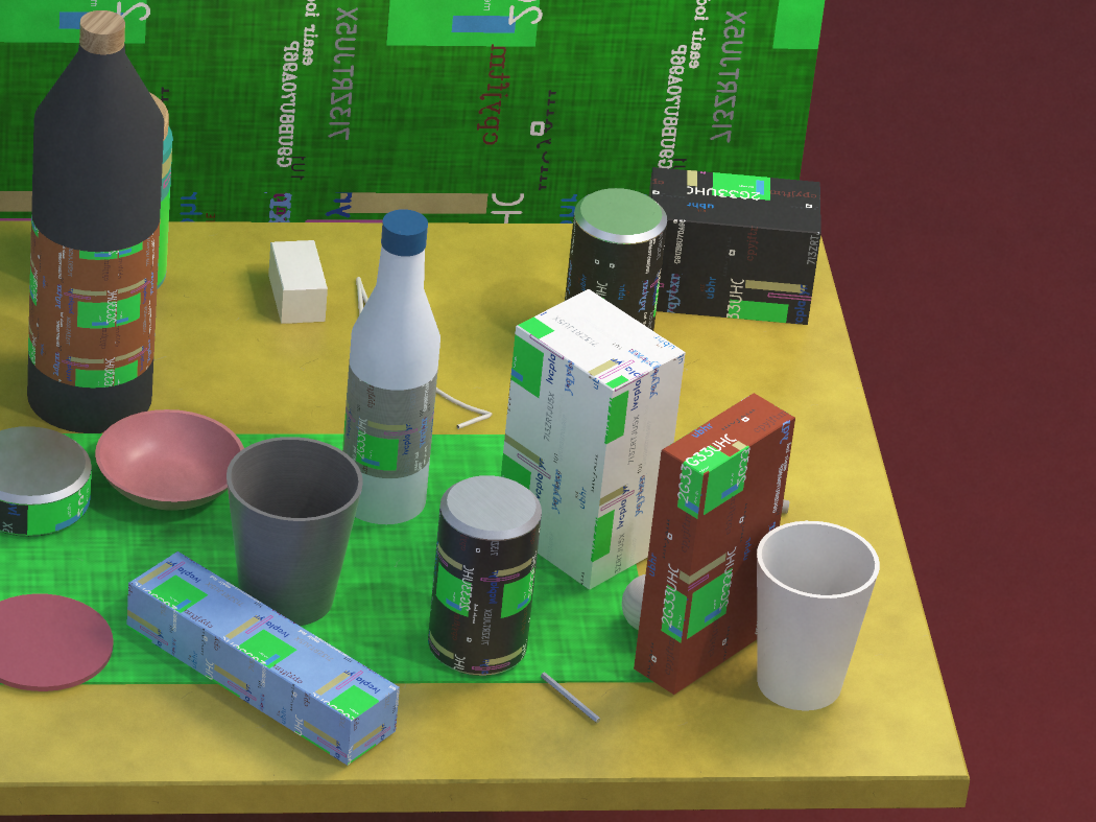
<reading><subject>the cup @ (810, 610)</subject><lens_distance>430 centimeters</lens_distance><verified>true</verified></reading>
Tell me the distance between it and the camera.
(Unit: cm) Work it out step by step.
Depth = 430.0 cm (given)
Answer: 430.0 cm
